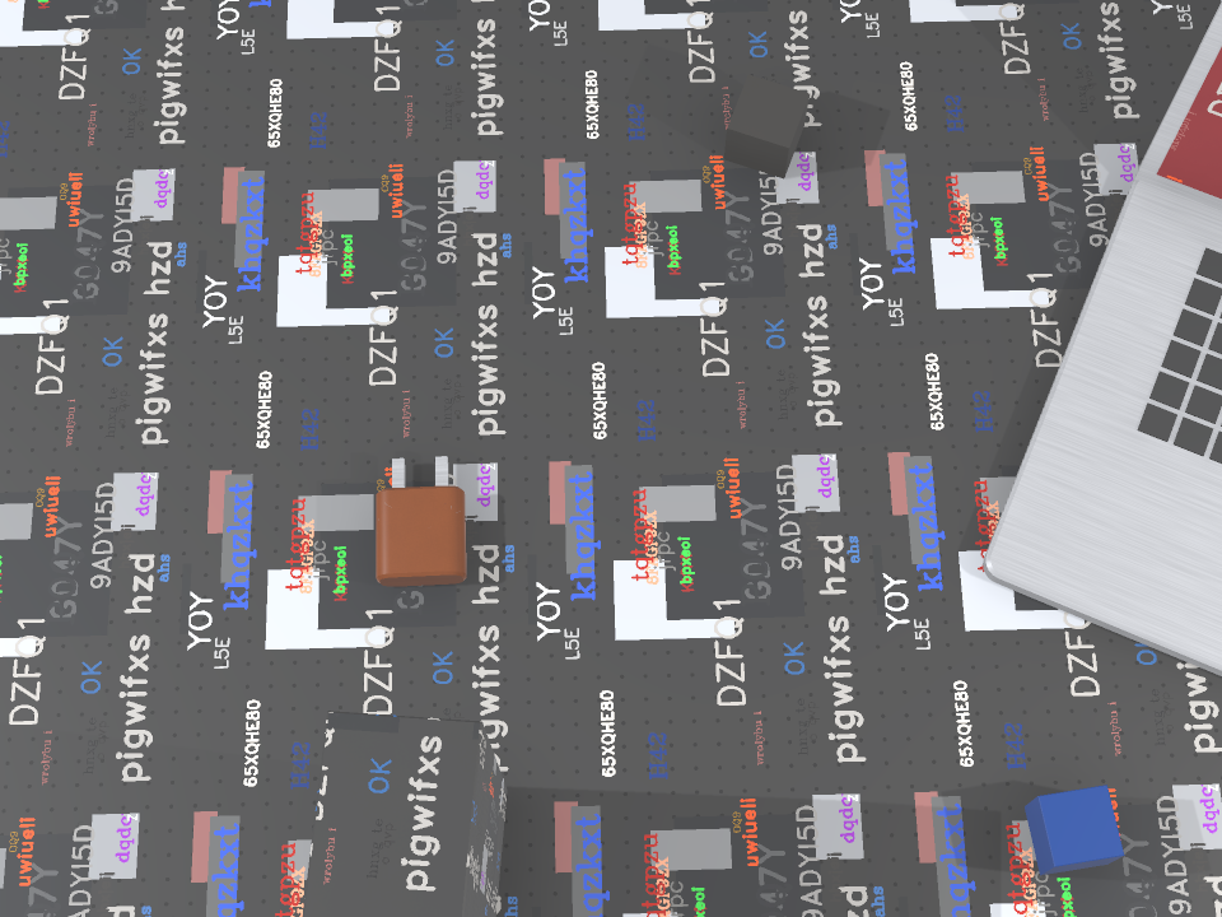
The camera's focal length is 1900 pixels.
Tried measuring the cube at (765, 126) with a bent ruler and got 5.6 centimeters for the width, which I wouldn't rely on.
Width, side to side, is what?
3.7 centimeters
